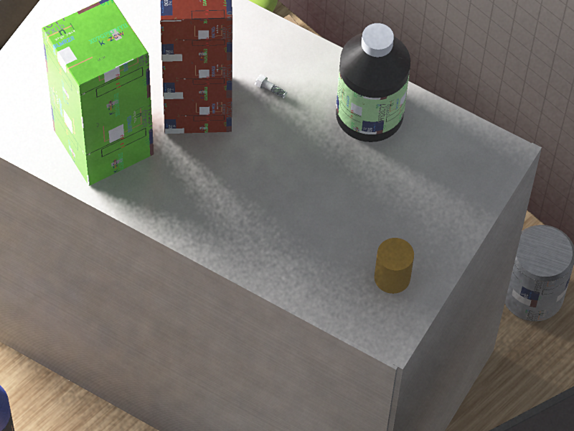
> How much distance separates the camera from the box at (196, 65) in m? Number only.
2.18
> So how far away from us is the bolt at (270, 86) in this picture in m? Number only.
2.31
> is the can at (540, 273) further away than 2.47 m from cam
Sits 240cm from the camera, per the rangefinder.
No.
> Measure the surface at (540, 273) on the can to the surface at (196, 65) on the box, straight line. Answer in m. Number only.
0.56
